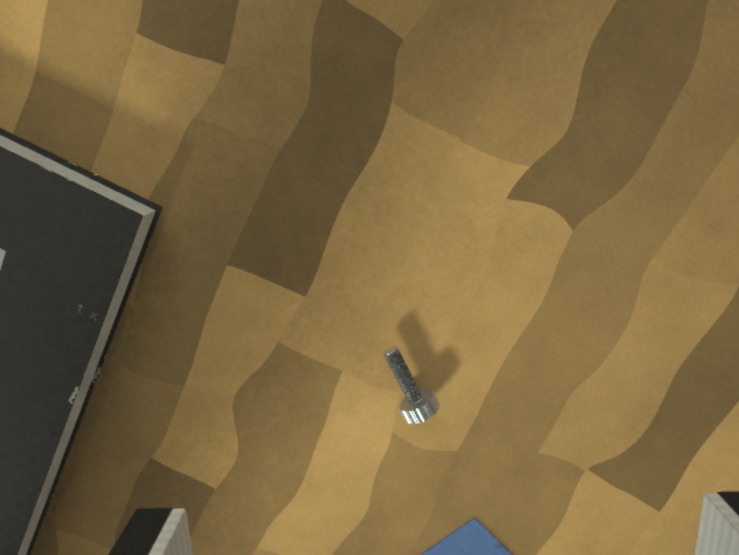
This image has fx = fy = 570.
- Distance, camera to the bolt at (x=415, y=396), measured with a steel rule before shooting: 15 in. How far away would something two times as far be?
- 30 in.
